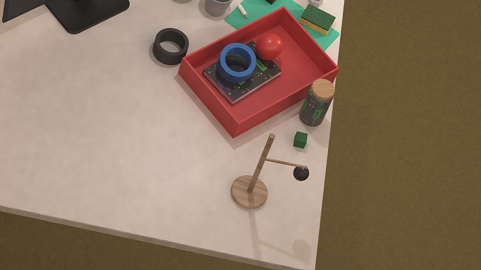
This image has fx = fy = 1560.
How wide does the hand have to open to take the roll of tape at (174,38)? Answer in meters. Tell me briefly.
Roughly 0.1 meters.

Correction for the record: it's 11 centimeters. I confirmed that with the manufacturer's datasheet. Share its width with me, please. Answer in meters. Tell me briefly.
0.11 meters

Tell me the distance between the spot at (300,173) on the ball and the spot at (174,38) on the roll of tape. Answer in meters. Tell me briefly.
It comes to 0.74 meters.

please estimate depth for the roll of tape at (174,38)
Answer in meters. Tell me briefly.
5.2 meters from the camera.

